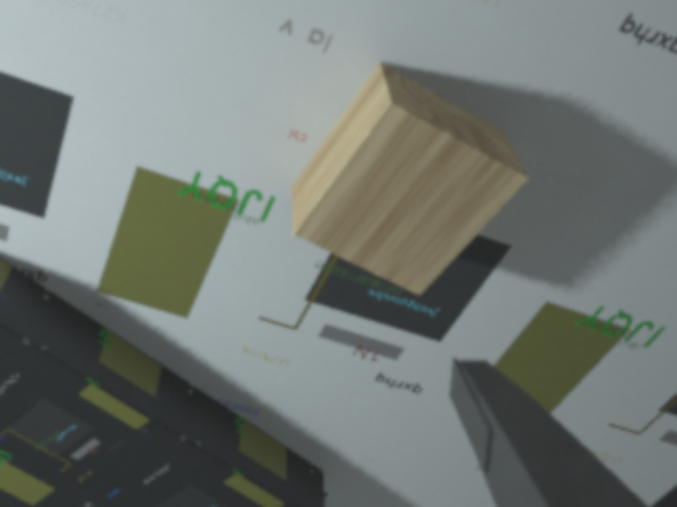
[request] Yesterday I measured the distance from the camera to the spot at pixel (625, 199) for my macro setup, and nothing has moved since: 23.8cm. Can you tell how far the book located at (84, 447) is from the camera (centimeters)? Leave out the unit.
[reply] 25.8
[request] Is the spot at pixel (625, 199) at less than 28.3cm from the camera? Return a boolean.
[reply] true
